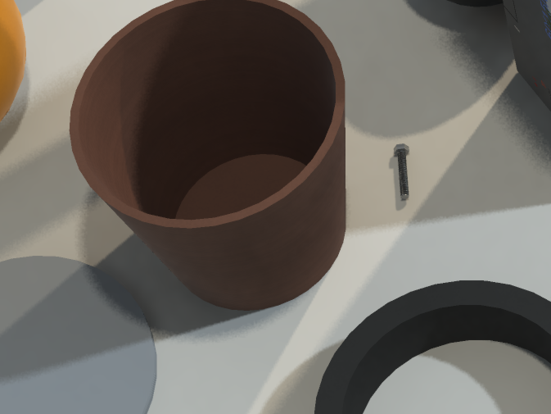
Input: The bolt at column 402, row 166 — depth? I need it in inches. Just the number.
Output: 32.6
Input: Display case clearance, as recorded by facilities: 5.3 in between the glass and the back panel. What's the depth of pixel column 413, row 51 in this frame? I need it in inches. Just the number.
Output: 33.7
